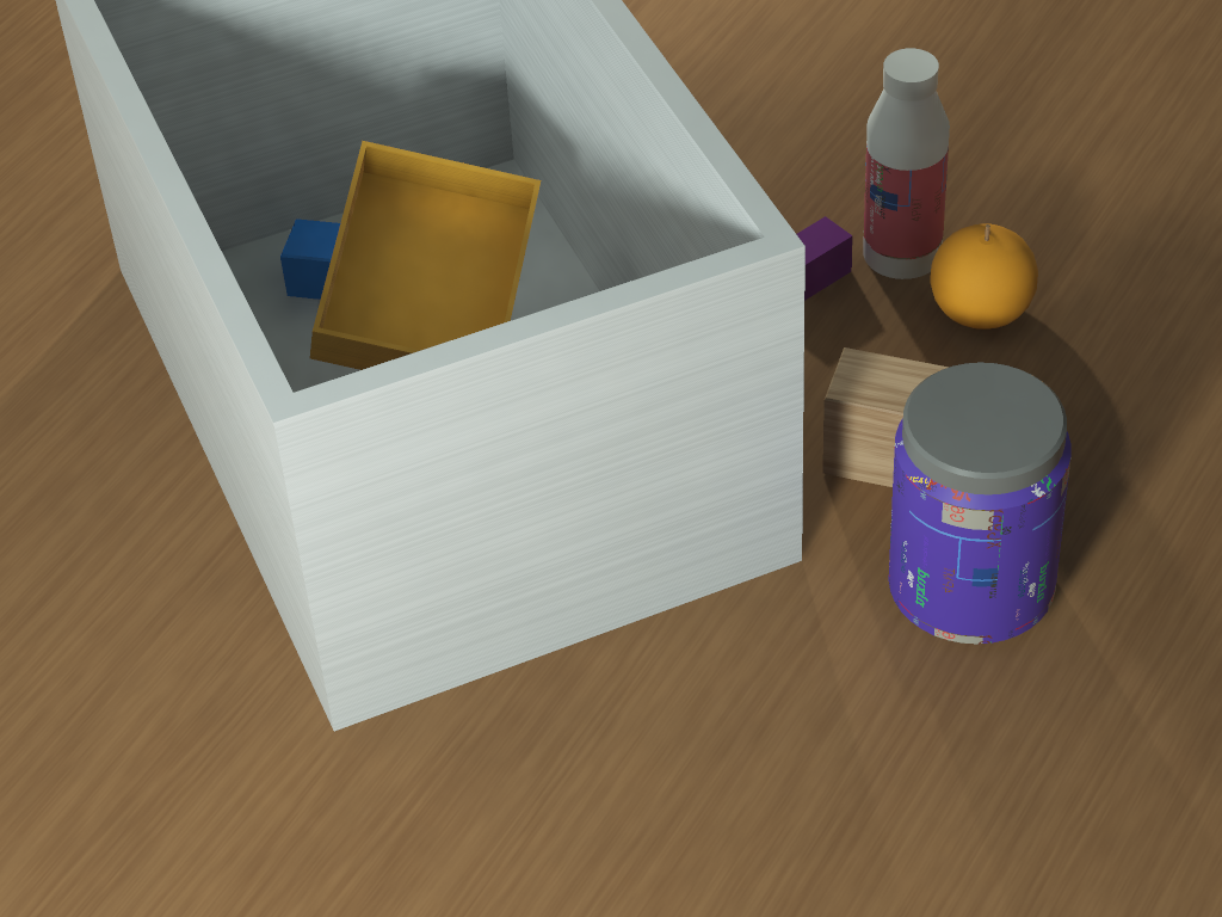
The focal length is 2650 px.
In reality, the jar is 0.08 m wide.
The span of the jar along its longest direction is 0.14 m.
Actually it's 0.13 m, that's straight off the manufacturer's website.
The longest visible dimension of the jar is 0.13 m.
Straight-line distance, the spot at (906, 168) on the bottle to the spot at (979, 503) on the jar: 0.25 m.
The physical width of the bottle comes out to 0.04 m.
